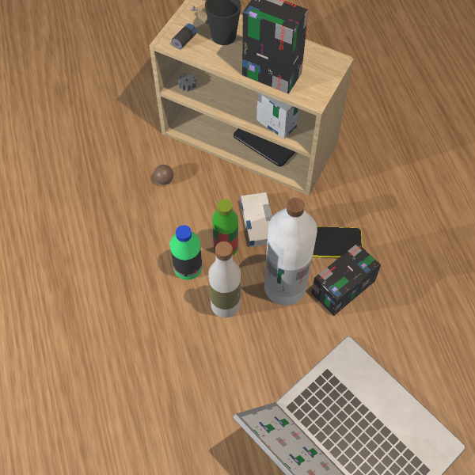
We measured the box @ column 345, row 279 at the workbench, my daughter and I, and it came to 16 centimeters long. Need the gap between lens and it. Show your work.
Actual size ≈ 16.0 cm (as stated)
Opposite edges: (319, 301), (371, 256)
Size in the image = √((371 − 319)² + (301 − 256)²) = 69 px
Focal length ≈ 720 px
Depth = focal length × actual size / size in the image = 720 × 16.0 / 69 = 167.0 cm
